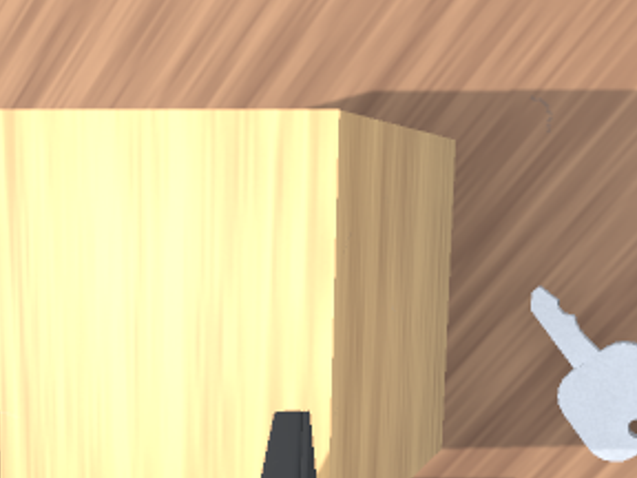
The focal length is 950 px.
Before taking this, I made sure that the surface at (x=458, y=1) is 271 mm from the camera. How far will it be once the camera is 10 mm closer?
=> 261 mm
